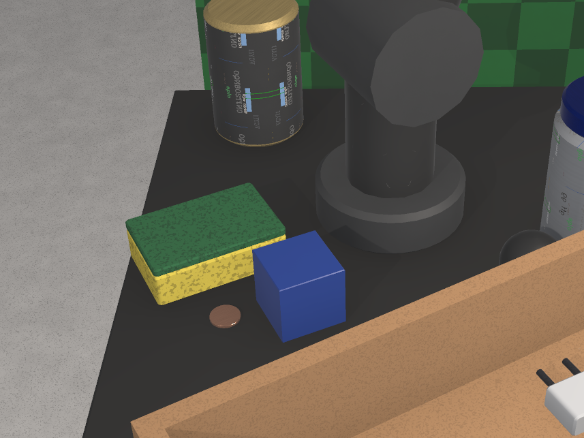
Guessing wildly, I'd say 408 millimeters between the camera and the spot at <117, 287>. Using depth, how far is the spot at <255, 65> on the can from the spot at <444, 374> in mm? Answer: 300 millimeters.
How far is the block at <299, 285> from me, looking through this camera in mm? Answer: 649 millimeters.
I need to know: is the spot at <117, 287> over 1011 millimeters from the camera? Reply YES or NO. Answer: YES.
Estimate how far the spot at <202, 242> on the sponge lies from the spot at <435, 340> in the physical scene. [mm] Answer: 187 millimeters.
